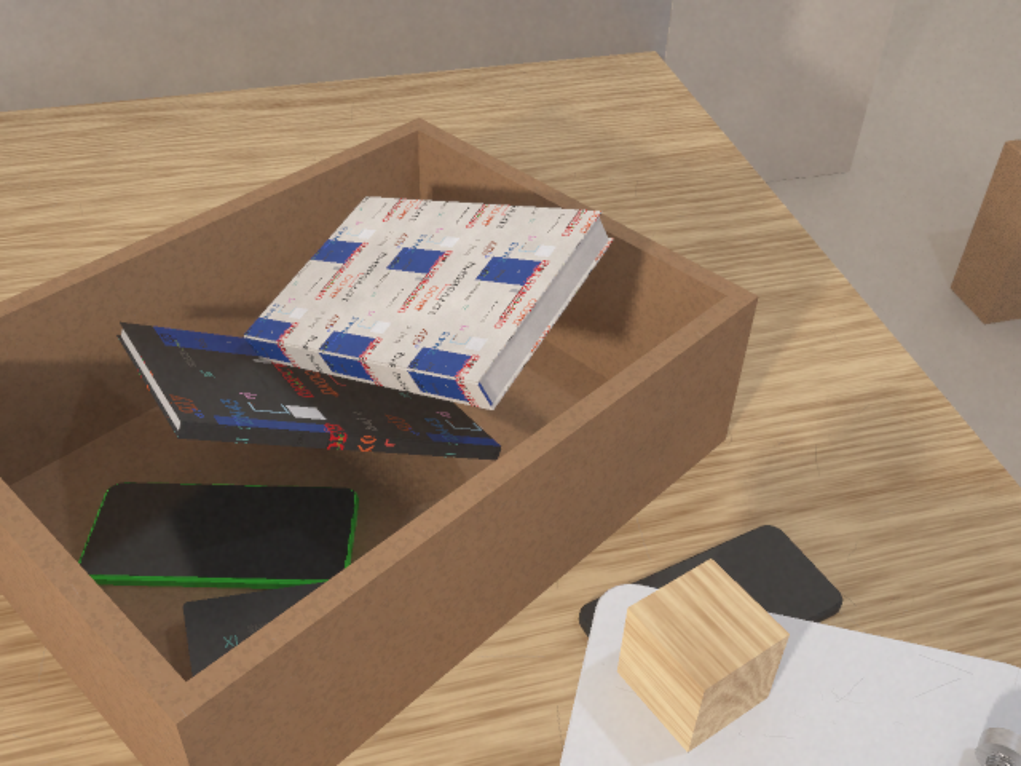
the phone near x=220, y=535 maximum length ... 15.4 centimeters.
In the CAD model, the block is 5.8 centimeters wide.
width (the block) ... 5.8 centimeters.
